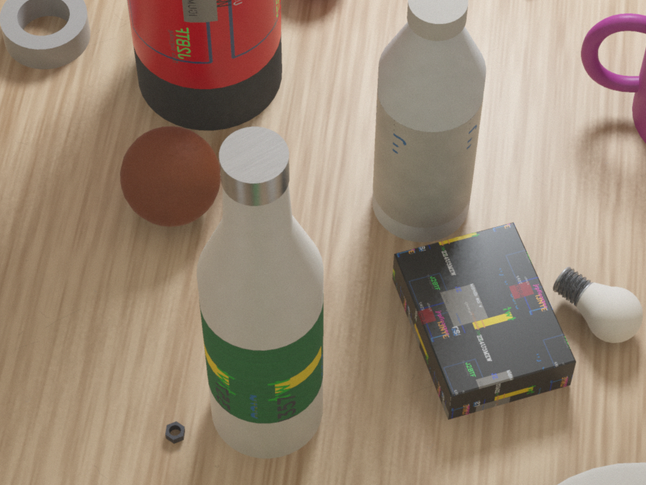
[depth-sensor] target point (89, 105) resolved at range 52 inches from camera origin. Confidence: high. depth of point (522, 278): around 47 inches
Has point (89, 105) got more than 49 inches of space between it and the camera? yes
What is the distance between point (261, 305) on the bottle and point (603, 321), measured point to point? around 11 inches
